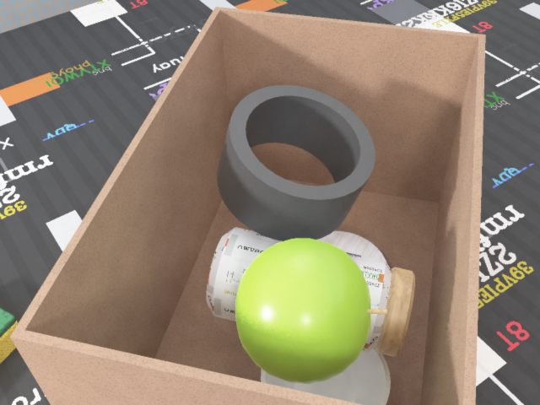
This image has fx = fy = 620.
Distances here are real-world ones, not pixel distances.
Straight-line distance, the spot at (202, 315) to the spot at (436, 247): 0.19 m.
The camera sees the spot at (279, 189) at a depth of 0.37 m.
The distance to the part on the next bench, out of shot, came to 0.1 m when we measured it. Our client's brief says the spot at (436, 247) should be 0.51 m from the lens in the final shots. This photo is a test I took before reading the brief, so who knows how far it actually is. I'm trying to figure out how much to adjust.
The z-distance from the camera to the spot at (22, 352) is 0.29 m.
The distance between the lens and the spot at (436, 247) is 0.5 m.
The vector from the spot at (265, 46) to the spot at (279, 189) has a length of 0.16 m.
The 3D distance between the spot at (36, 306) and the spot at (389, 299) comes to 0.2 m.
